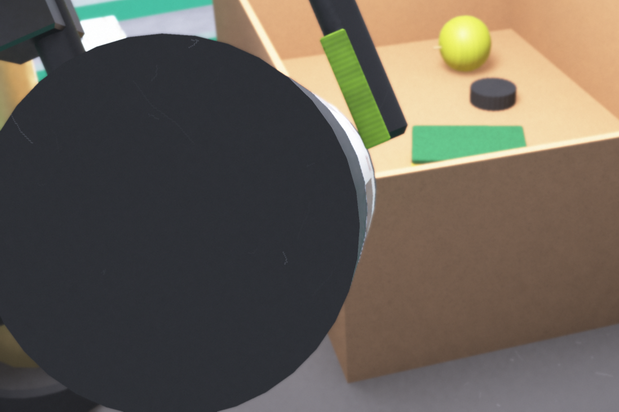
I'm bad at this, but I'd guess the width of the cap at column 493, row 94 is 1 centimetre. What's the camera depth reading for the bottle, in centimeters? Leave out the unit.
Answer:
14.6
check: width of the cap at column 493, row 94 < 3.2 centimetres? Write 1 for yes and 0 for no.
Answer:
0
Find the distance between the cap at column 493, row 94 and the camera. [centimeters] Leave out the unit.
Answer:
105.2
